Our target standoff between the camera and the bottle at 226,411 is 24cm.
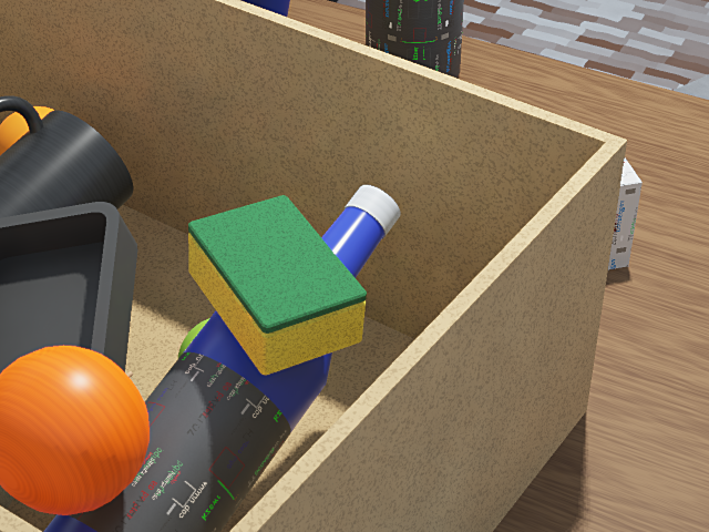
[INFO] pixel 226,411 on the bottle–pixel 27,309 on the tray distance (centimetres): 16
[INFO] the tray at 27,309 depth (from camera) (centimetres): 81.7
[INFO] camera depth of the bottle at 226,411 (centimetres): 73.3
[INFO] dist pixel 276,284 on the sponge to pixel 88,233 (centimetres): 16.3
